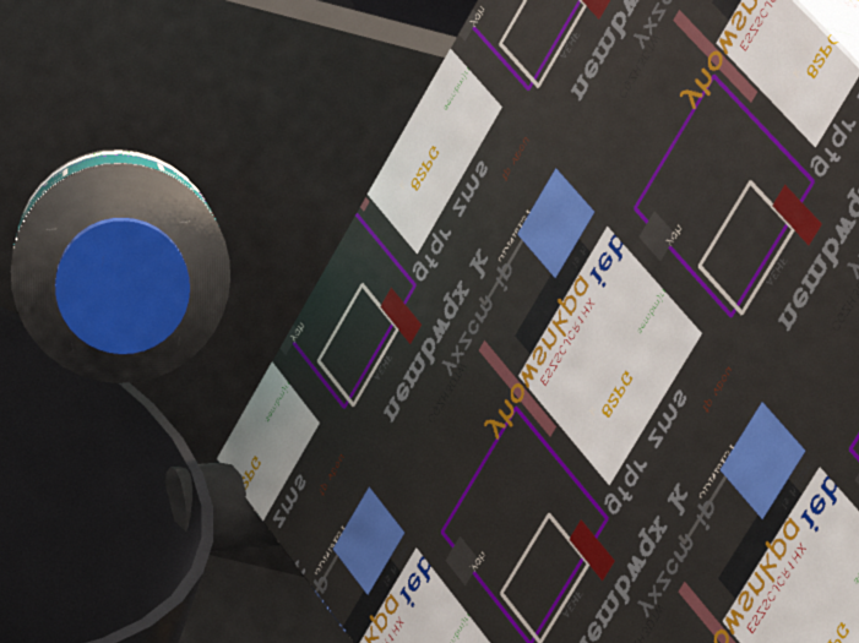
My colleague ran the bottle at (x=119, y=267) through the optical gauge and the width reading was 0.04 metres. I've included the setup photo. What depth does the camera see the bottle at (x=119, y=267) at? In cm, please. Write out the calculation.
True size ~ 4.0 cm (from the question)
Endpoints: (11, 266), (229, 266)
Size in the image = 229 - 11 = 218 px
Focal length ~ 4550 px
Distance from the camera = focal length * true size / size in the image = 4550 * 4.0 / 218 = 83.5 cm
